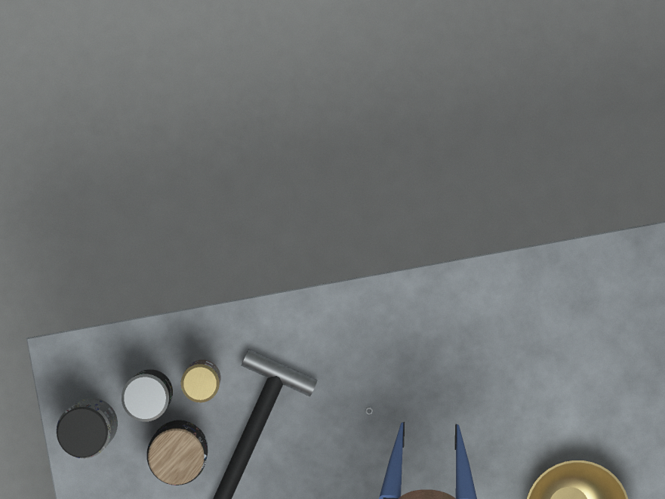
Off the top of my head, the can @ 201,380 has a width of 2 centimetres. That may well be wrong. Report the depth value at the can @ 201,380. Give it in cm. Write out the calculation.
True size ≈ 5.1 cm
Edge pixels: (184, 373), (217, 389)
Size in pixels = √((217 - 184)² + (389 - 373)²) = 37 px
Focal length ≈ 1460 px
Depth = focal length × true size / size in pixels = 1460 × 5.1 / 37 = 201.2 cm
